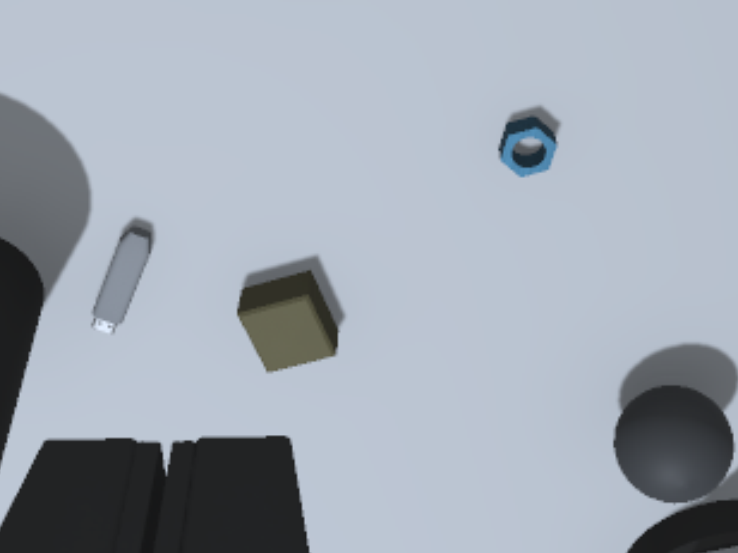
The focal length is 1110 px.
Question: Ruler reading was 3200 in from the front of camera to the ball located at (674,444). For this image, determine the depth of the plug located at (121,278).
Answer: 15.1 in

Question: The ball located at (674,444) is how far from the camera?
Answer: It looks closer to 15.1 in, so I'd double-check that 3200 in.

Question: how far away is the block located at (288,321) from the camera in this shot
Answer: 15 in

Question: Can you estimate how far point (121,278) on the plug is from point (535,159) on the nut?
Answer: 5.8 in

